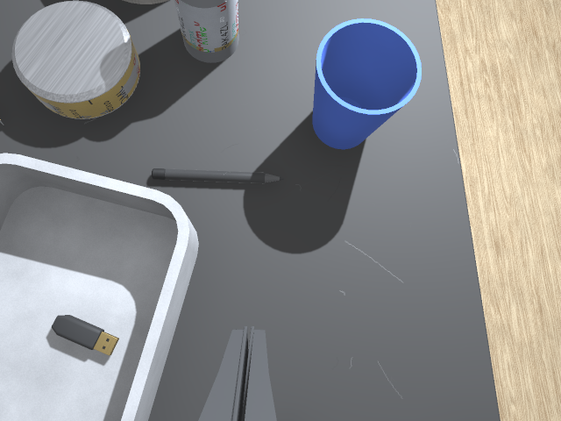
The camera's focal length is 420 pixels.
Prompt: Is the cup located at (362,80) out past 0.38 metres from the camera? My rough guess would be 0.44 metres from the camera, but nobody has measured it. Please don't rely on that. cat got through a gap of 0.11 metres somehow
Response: No.

